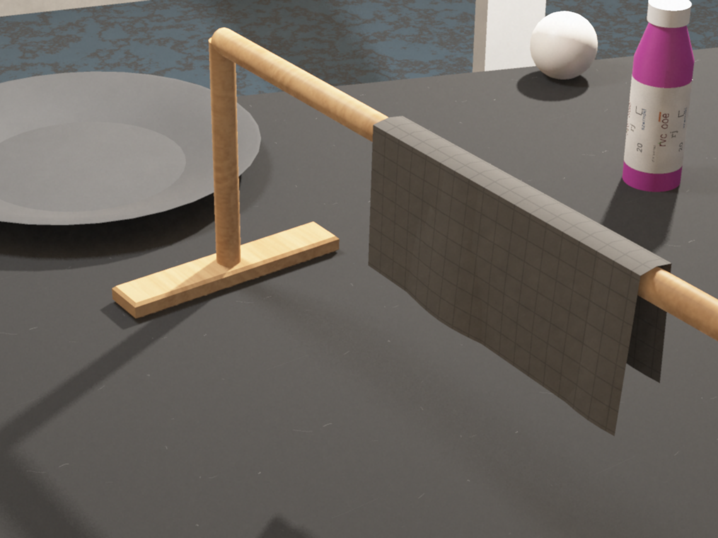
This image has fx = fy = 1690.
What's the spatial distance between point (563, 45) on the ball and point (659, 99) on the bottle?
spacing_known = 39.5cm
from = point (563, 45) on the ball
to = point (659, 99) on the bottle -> 39.5cm.
